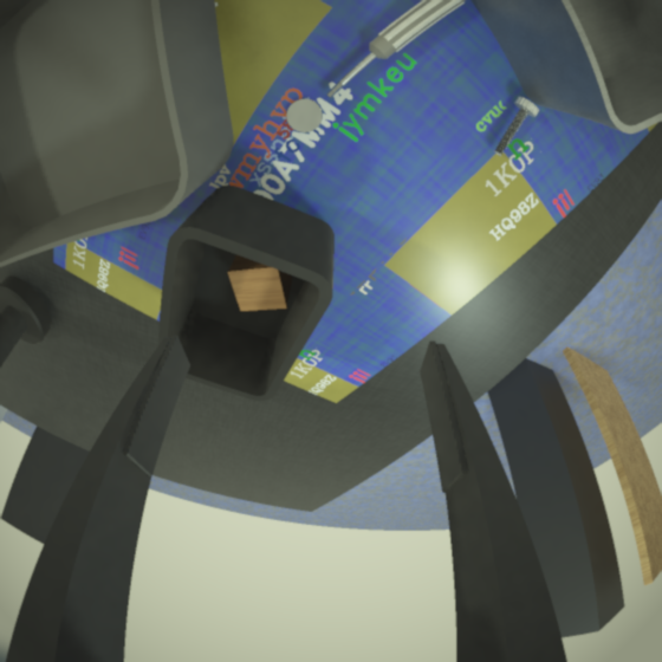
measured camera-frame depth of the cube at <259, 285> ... 18.8 cm.
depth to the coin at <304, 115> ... 14.5 cm.
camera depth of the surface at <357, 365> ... 29.2 cm.
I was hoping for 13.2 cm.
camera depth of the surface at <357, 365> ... 29.2 cm.
